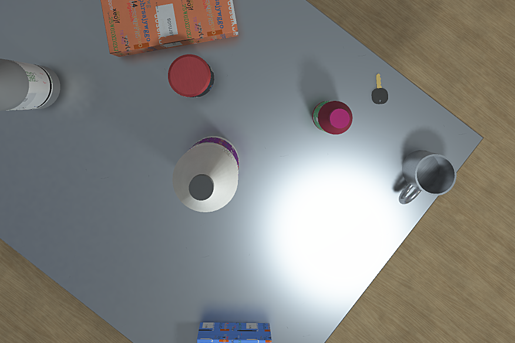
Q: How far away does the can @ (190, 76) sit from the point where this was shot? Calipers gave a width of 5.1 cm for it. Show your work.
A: Real size = 5.1 cm, as given
Endpoints: (168, 75), (214, 75)
Apparent size = 214 - 168 = 46 px
Focal length ≈ 590 px
Depth = focal length · real size / apparent size = 590 · 5.1 / 46 = 65.4 cm
